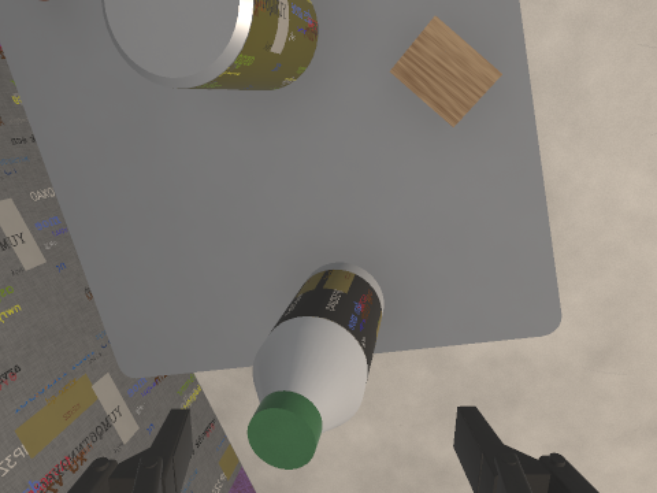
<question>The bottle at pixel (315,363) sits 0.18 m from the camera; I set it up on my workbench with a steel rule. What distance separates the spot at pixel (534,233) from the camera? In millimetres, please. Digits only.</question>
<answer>243</answer>
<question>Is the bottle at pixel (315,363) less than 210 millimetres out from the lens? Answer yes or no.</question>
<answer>Yes.</answer>
